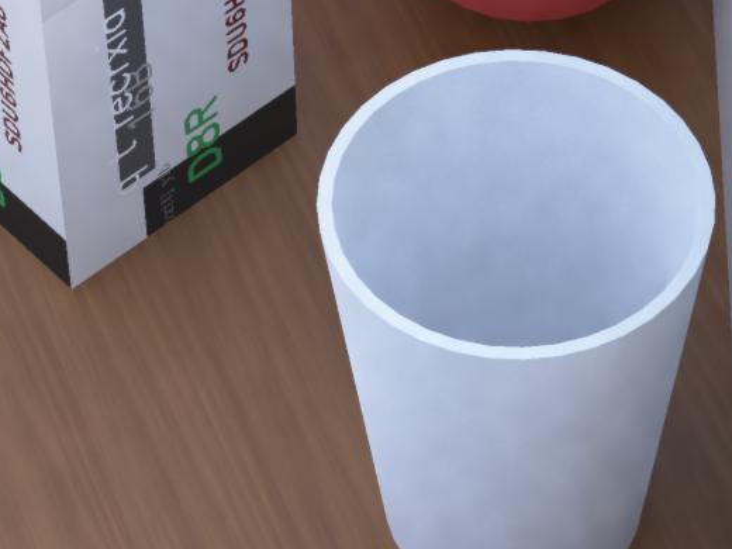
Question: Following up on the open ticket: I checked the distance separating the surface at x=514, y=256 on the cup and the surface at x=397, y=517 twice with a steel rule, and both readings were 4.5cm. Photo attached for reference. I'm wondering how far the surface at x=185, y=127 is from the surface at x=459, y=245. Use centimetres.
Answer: Straight line: 6.2 cm.

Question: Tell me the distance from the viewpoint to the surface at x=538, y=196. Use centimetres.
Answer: 72.5 cm from the camera.

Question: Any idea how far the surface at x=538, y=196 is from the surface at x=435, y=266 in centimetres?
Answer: It comes to 2 cm.

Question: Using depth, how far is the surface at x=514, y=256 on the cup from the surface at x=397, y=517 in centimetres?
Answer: No need to estimate: it's 4.5 cm.

